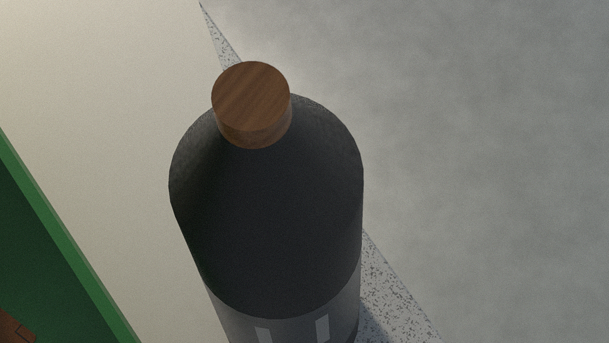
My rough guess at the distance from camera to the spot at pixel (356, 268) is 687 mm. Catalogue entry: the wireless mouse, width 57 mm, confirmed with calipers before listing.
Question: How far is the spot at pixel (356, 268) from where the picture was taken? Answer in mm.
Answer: approximately 529 millimeters

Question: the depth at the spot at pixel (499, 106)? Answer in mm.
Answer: approximately 1684 millimeters

